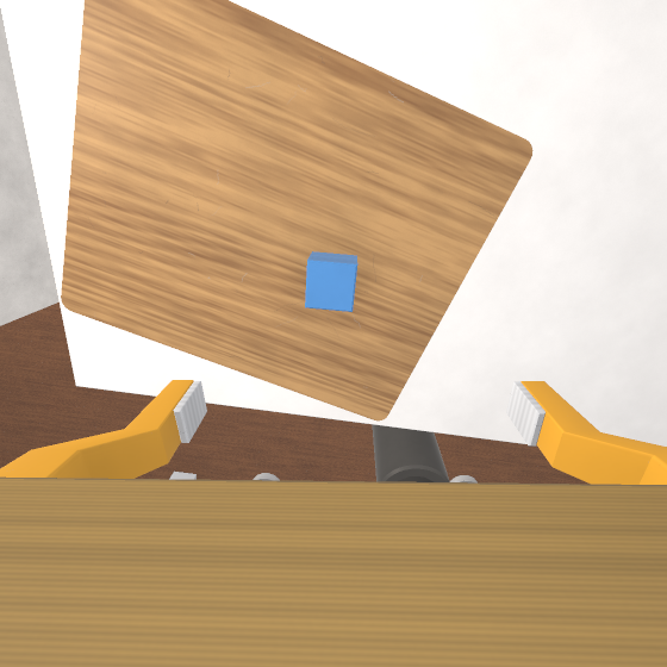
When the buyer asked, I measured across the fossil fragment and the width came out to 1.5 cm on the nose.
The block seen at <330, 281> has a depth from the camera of 30.8 cm.
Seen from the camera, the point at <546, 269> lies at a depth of 33.8 cm.
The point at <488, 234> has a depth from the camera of 32.7 cm.
